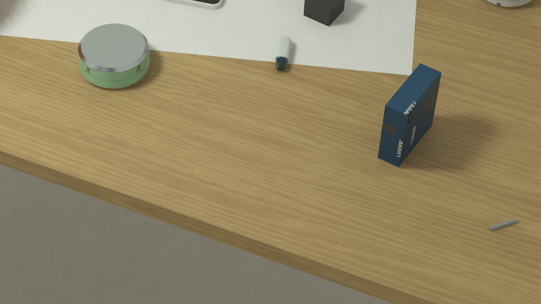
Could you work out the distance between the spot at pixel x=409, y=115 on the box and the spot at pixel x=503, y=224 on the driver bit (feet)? 0.5 ft.
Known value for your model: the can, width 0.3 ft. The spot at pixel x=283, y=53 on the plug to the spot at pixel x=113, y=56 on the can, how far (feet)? 0.7 ft.
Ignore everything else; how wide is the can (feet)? 0.3 ft.
